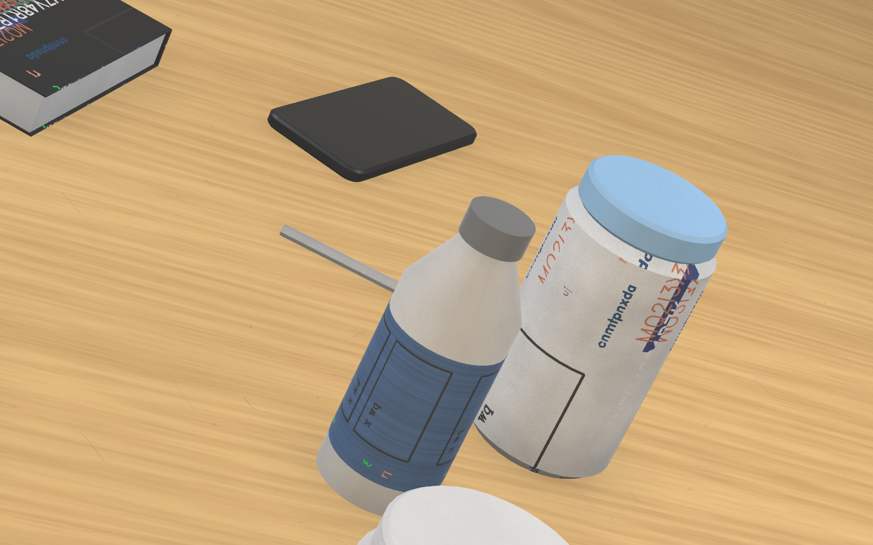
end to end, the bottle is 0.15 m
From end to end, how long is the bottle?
The stated value is 0.15 m.

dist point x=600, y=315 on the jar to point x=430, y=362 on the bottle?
I get 0.109 m.

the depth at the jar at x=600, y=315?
1.039 m from the camera.

